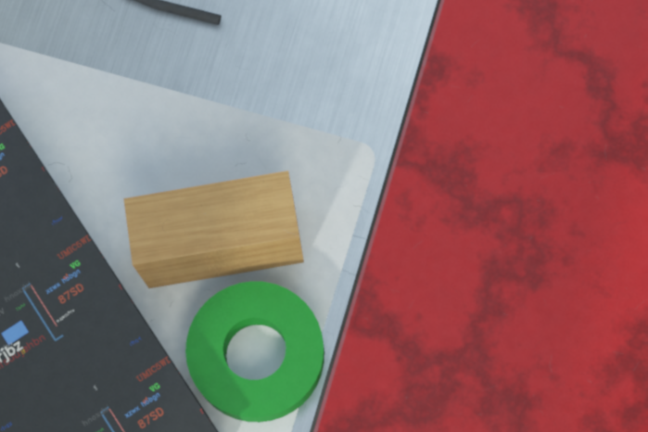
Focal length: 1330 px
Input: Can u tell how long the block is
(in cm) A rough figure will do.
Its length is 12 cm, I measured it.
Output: The longest visible dimension of the block is 12 cm.
